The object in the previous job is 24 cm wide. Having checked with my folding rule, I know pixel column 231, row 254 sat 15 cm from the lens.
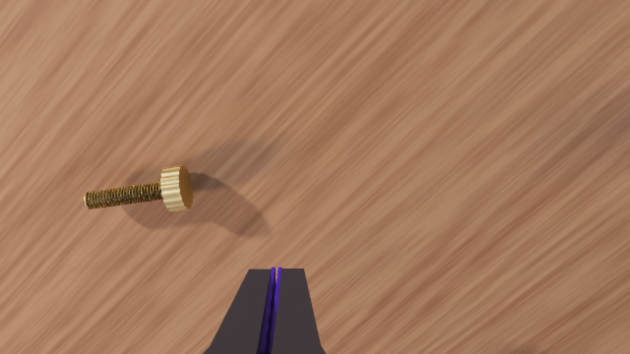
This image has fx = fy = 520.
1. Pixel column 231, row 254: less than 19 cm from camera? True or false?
true
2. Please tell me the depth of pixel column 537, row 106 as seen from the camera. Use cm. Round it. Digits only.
13
